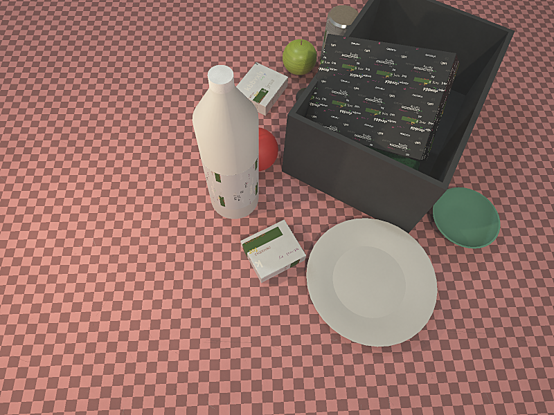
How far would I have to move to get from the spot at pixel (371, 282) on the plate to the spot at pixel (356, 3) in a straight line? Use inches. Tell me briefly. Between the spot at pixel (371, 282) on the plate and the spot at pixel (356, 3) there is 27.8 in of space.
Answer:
27.8 in
